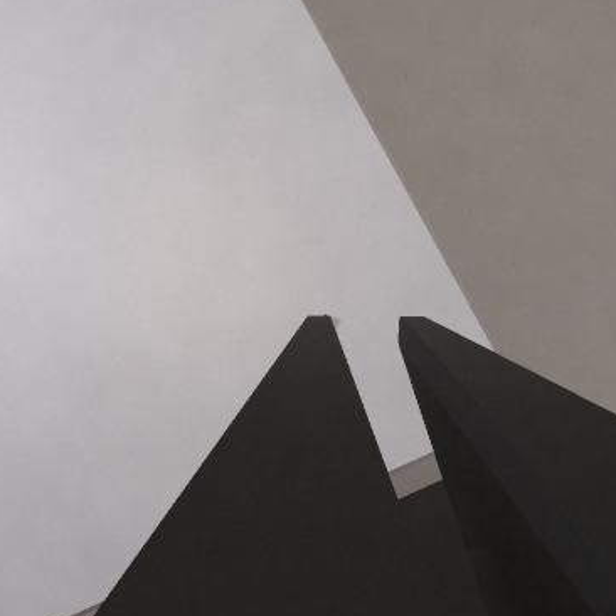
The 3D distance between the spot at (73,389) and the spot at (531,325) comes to 74.2 cm.
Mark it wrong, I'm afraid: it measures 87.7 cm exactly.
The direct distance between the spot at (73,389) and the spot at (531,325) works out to 87.7 cm.
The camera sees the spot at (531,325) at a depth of 100.5 cm.
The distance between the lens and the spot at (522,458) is 7.3 cm.
